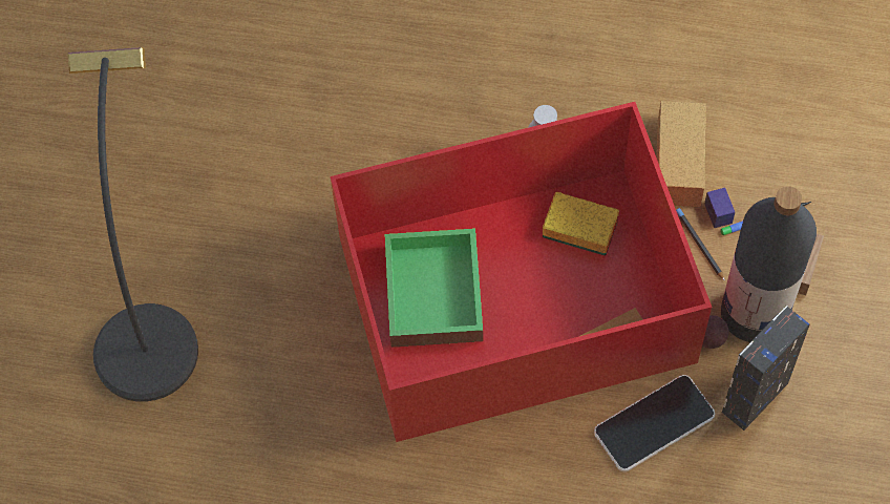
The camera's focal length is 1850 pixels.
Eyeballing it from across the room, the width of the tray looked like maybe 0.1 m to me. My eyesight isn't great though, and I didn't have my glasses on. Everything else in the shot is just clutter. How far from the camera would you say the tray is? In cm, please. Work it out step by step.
Physical span ≈ 12.3 cm
Opposite edges: (388, 290), (479, 284)
Apparent span = √((479 - 388)² + (290 - 284)²) = 91 px
Depth = focal length × physical span / apparent span = 1850 × 12.3 / 91 = 250.1 cm
